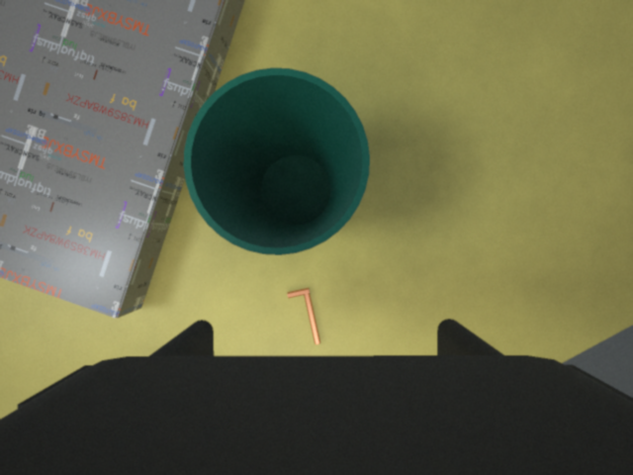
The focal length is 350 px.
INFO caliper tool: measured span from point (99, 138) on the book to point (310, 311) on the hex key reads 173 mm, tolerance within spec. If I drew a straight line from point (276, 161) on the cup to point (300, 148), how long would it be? Around 22 mm.
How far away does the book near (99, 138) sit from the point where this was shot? Around 217 mm.
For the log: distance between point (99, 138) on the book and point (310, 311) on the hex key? 173 mm.
